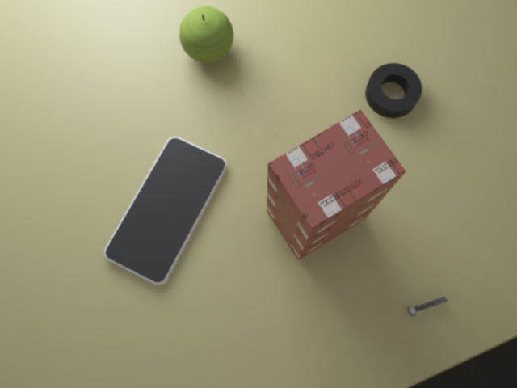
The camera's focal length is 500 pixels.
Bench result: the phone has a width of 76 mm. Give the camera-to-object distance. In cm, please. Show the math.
Real size = 7.6 cm (your figure)
Opposite edges: (137, 193), (197, 226)
Size in pixels = √((197 - 137)² + (226 - 193)²) = 68 px
Distance = focal length × real size / size in pixels = 500 × 7.6 / 68 = 55.9 cm
